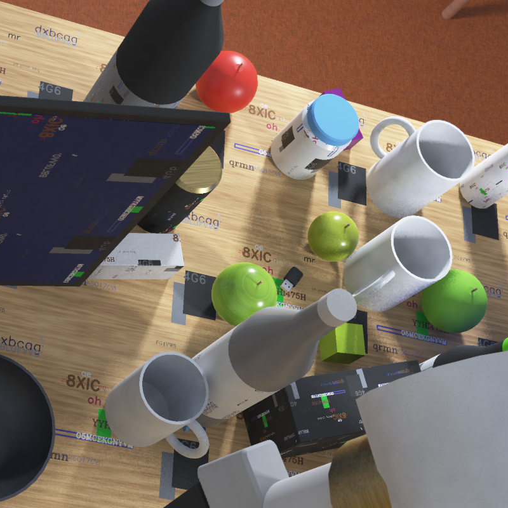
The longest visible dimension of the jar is 116 mm.
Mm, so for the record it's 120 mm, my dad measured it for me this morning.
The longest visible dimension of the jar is 120 mm.
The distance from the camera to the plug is 1378 mm.
